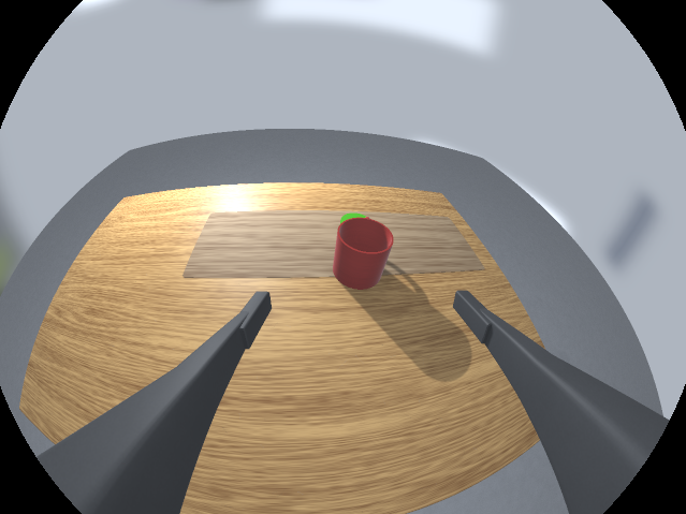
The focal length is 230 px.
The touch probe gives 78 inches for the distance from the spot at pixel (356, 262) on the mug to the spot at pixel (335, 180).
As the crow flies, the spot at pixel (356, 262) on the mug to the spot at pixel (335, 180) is 78 inches.
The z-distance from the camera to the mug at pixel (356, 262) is 11 inches.
